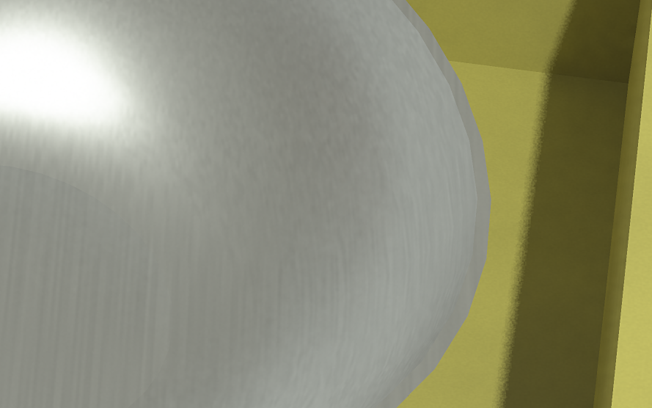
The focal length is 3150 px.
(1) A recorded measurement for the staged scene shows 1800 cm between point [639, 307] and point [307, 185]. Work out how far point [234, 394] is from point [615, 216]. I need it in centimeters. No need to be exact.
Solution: 15 cm
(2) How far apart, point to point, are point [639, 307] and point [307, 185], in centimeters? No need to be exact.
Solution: That 1800 cm doesn't fit this picture. I'd estimate 12 cm.
